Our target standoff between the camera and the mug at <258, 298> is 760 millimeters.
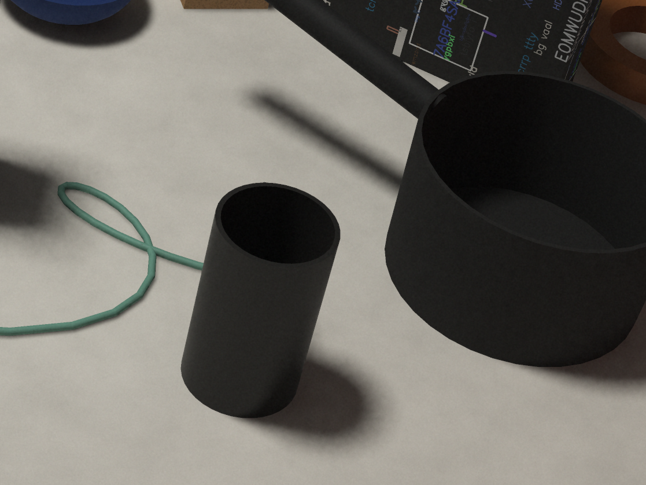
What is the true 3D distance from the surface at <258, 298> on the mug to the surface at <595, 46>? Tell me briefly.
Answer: Around 477 millimeters, point to point.
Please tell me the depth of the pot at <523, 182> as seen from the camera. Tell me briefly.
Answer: Approximately 1239 millimeters.
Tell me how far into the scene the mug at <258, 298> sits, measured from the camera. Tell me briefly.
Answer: 985 millimeters or so.
